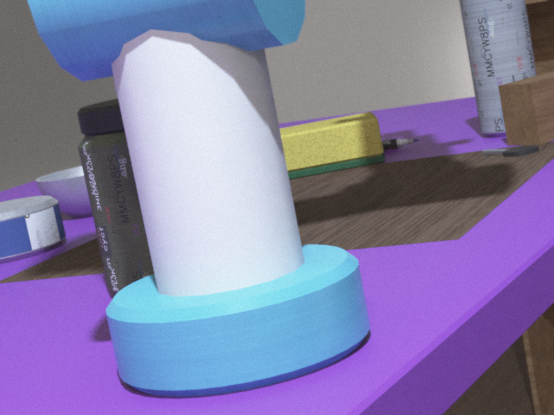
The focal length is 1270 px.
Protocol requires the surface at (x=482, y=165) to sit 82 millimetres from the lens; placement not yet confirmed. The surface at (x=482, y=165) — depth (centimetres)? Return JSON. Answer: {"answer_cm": 92.3}
